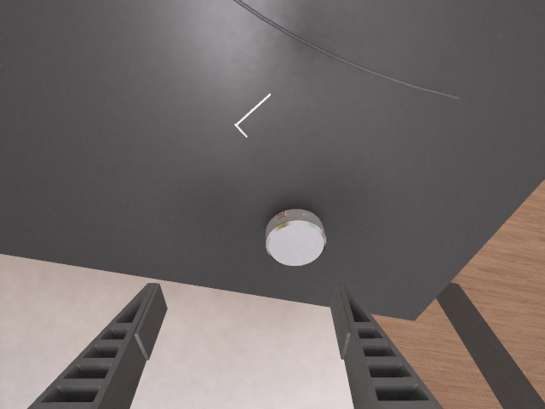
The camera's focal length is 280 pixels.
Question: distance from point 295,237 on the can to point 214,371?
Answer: Around 378 millimetres, point to point.

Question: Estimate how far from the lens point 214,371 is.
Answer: Its depth is about 567 millimetres.

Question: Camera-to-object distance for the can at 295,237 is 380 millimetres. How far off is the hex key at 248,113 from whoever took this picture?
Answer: 319 millimetres.

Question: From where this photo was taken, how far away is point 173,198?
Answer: It's 383 millimetres away.

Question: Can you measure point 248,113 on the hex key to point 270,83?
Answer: It comes to 41 millimetres.

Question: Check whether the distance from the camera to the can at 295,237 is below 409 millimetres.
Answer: Yes.

